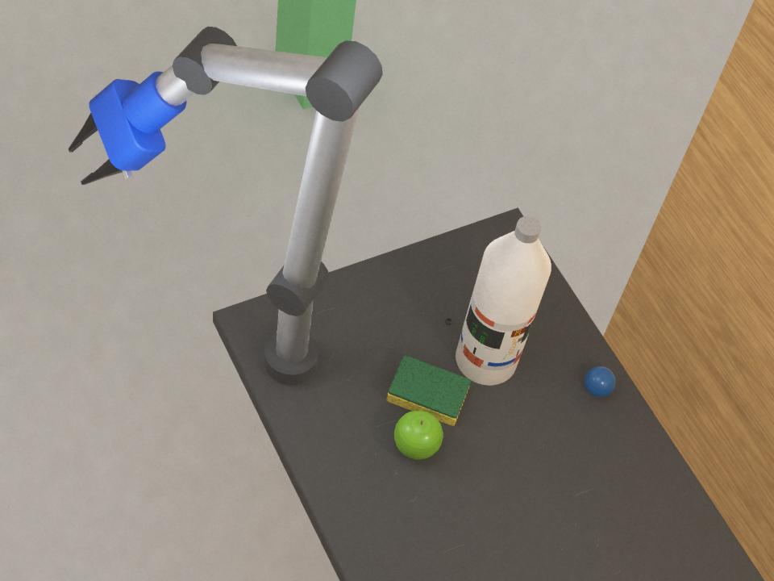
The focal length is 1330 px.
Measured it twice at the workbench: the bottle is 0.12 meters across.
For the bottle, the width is 0.12 meters.
